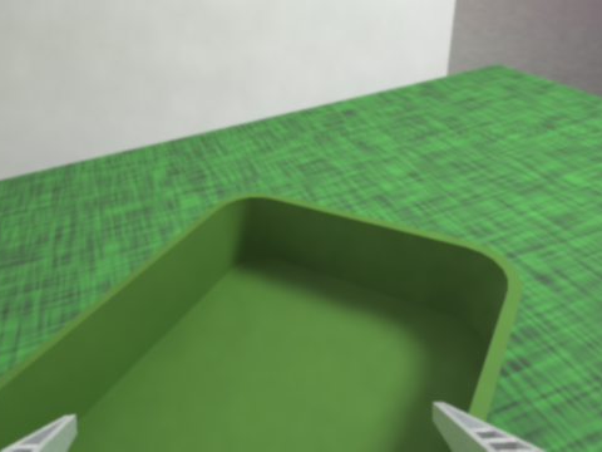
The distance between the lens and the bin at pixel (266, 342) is 11 inches.
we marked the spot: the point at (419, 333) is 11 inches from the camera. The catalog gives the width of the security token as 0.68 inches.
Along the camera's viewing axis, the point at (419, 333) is 11 inches out.
